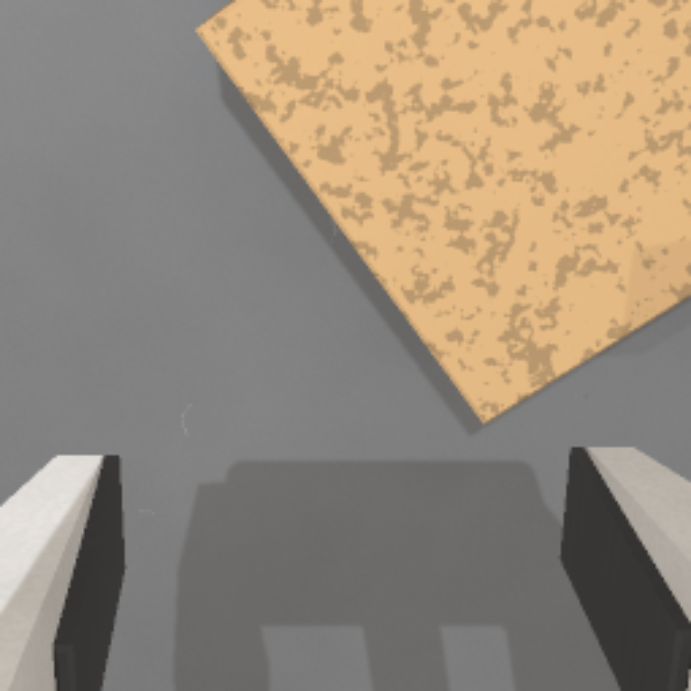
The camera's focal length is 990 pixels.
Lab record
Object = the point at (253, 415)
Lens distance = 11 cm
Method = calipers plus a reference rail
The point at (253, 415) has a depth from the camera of 11 cm.
